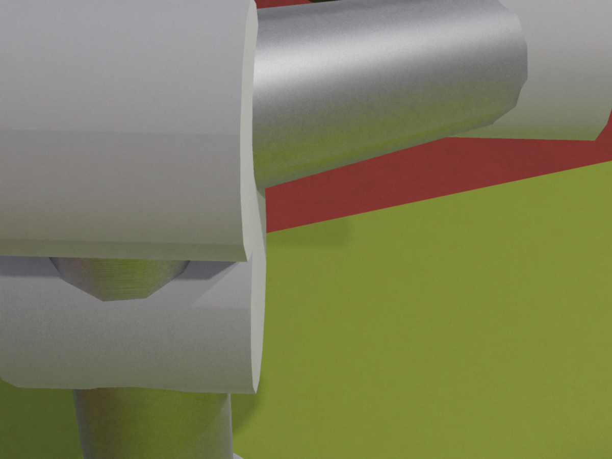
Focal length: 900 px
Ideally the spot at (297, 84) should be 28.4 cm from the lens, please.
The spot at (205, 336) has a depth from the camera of 35.3 cm.
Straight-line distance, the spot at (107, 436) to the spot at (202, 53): 19.5 cm.
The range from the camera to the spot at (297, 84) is 34.6 cm.
